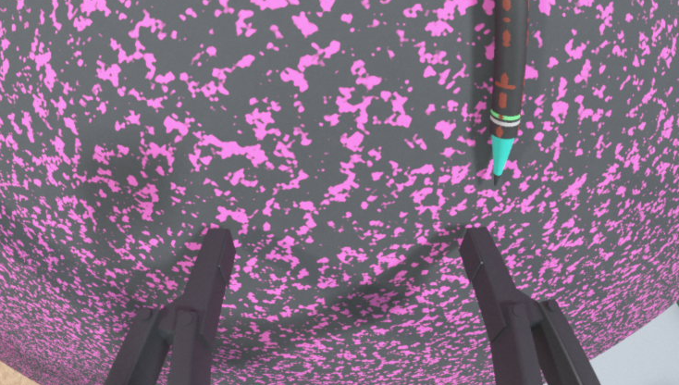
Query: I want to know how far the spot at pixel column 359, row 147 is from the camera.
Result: ~111 millimetres
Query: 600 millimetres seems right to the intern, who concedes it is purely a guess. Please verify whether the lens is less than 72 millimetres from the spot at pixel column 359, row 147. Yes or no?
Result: no
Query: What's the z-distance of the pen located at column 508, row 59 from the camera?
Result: ~82 millimetres
